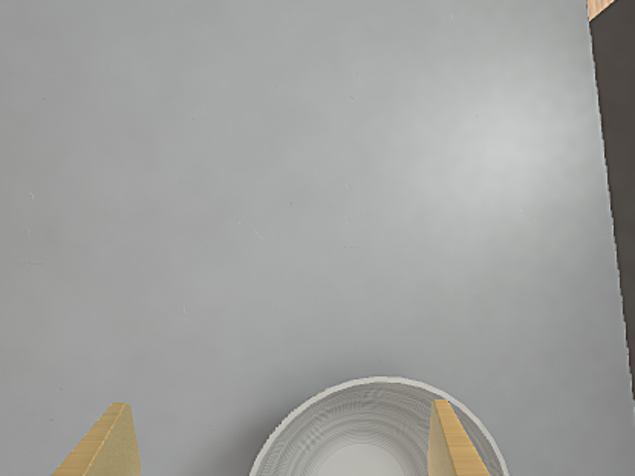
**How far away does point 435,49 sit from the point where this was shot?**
438 mm

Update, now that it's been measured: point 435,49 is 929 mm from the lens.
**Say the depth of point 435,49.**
929 mm

